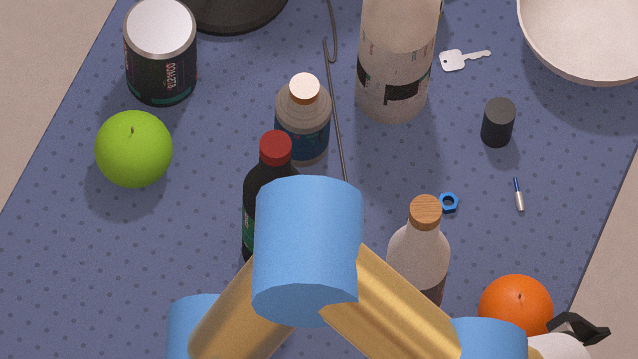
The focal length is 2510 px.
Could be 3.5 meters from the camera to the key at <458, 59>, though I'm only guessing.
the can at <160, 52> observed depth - 2.5 meters.
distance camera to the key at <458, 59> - 2.6 meters.
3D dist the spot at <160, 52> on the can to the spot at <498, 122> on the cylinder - 0.3 meters.
